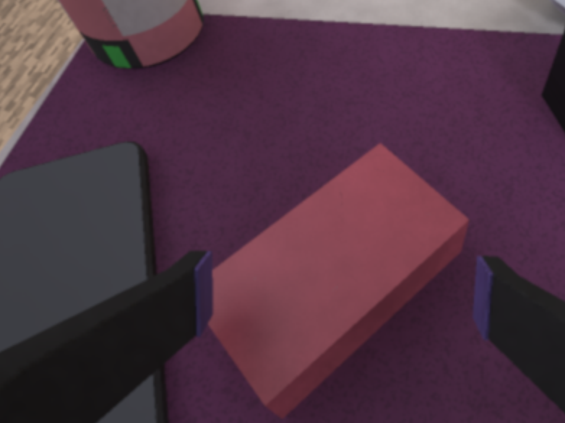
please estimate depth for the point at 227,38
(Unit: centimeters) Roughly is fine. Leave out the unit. 30
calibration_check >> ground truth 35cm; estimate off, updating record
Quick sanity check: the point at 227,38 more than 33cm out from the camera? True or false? true
